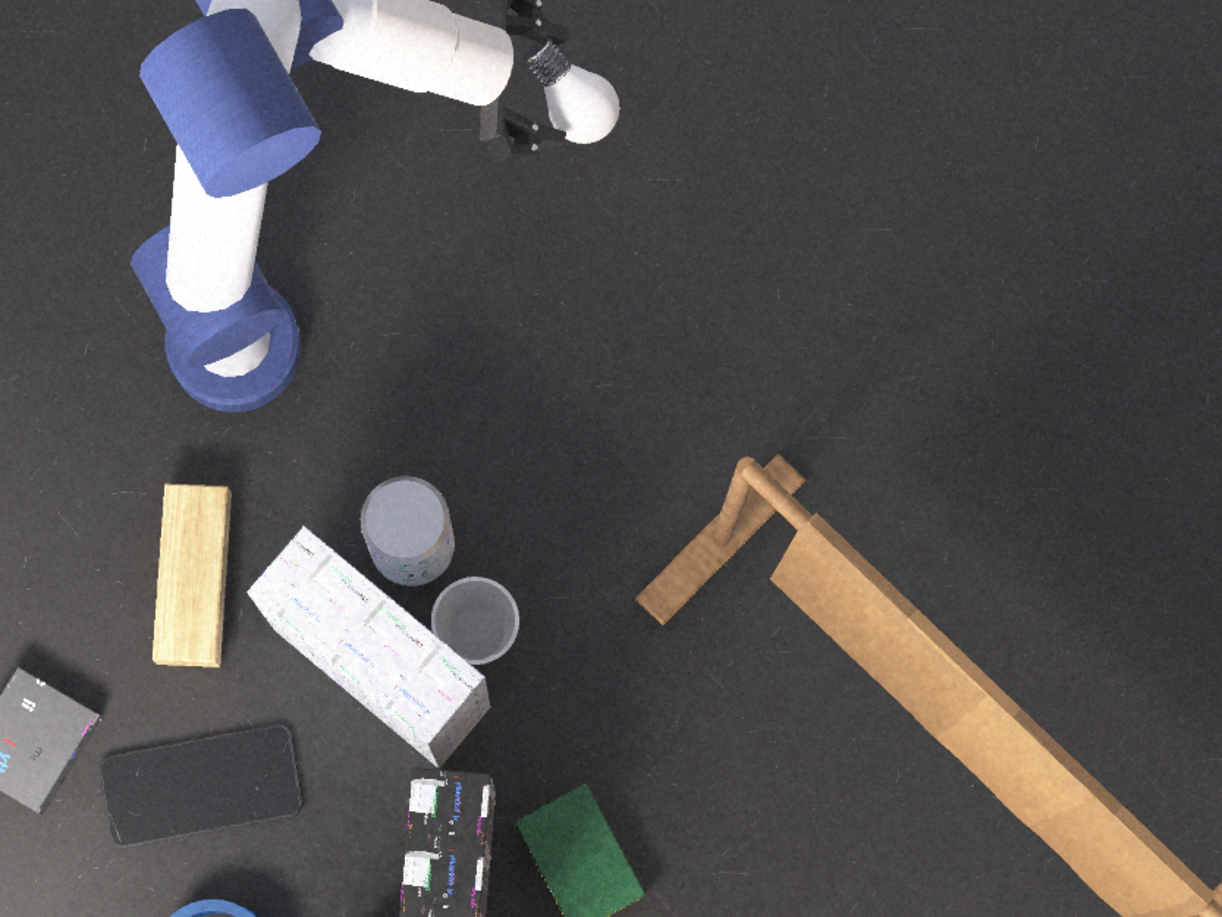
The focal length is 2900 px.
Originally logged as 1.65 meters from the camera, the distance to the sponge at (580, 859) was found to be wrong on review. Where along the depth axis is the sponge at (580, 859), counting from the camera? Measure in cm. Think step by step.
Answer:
Actual size ~ 9.5 cm
Endpoints: (549, 802), (609, 915)
Apparent size = sqrt((609 - 549)**2 + (915 - 802)**2) = 128 px
Depth = focal length * actual size / apparent size = 2900 * 9.5 / 128 = 215.2 cm
